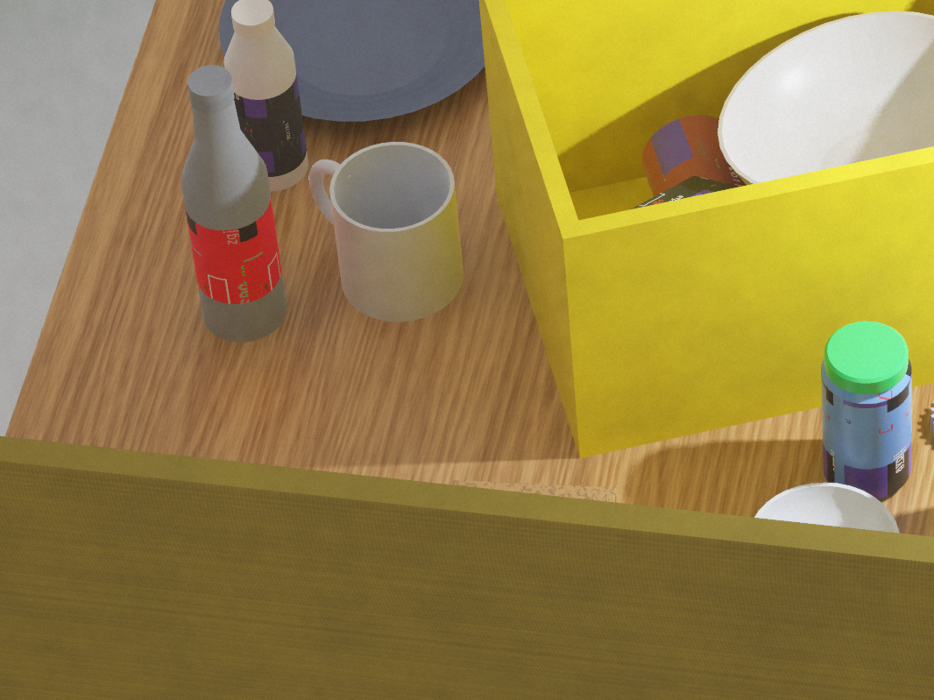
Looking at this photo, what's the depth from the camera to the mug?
The mug sits about 3.28 m away.
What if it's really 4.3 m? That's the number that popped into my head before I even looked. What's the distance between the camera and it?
Roughly 3.28 m from the viewpoint.
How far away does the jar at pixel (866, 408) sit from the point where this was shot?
It's about 3.13 m away.
